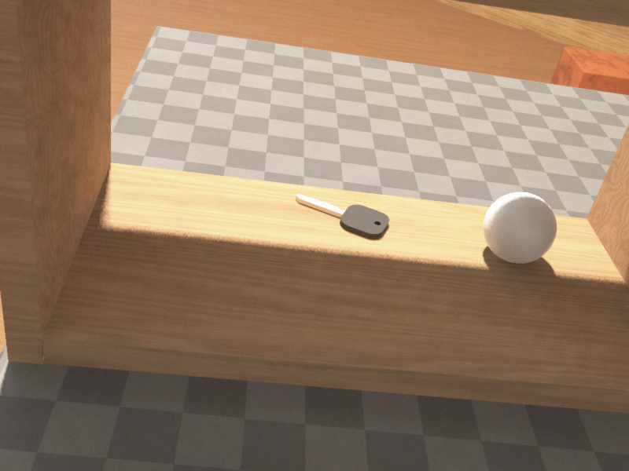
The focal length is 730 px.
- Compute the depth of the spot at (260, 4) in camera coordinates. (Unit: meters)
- approx. 3.223 m
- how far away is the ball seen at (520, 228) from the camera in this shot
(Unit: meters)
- approx. 0.399 m
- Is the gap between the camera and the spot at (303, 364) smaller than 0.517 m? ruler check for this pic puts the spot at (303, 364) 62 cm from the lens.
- no
